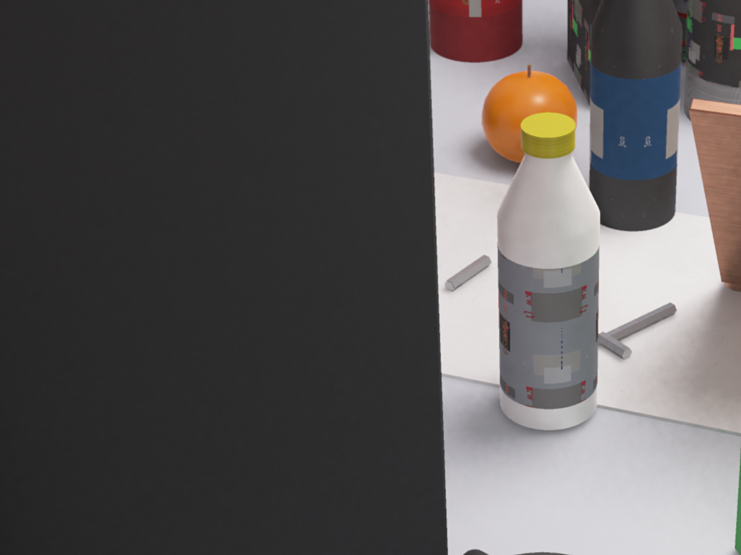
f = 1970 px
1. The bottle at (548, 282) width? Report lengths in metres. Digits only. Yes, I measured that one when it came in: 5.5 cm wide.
0.055
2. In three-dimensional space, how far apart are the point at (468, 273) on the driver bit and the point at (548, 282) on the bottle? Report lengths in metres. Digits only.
0.191
